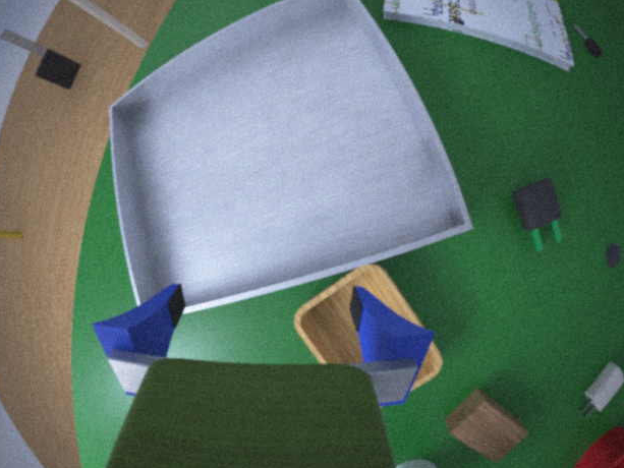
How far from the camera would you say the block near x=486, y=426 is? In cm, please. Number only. 17
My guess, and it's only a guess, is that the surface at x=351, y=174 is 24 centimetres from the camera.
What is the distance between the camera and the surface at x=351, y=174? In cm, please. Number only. 22
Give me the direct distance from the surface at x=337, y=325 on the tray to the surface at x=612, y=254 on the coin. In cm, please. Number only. 27
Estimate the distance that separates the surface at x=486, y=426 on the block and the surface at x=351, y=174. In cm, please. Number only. 24
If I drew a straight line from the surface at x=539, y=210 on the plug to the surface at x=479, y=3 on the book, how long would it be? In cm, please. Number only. 21
